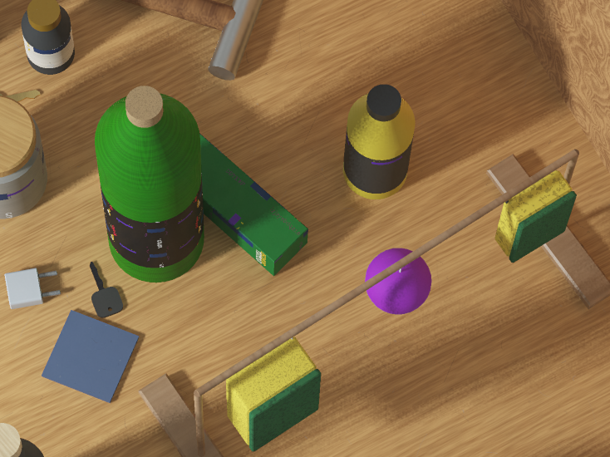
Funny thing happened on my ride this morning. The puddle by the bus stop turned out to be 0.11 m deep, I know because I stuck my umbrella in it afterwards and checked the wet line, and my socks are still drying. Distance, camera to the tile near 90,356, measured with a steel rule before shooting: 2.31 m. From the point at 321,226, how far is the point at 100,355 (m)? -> 0.24 metres
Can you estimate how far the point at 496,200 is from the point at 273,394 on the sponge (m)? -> 0.25 metres
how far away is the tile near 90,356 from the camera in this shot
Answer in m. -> 2.31 metres
